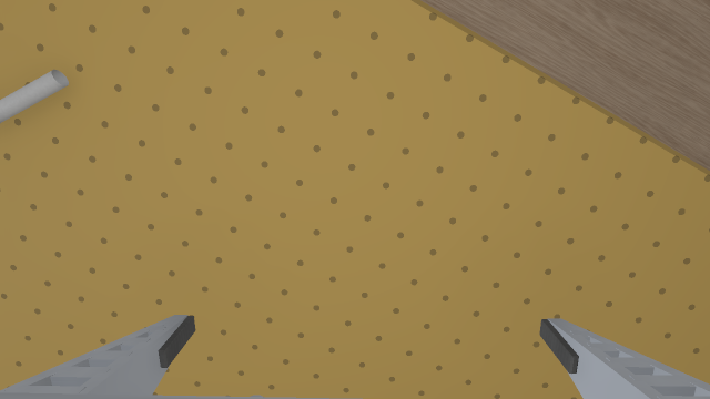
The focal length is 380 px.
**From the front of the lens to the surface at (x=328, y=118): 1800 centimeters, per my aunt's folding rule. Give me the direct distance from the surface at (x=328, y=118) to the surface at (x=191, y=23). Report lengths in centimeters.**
5.2 centimeters

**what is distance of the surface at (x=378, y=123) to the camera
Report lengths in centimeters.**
12.5 centimeters

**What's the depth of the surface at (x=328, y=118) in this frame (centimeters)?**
It looks closer to 12.5 centimeters, so I'd double-check that 1800 centimeters.

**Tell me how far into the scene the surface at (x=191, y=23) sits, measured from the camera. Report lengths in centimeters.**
11.9 centimeters

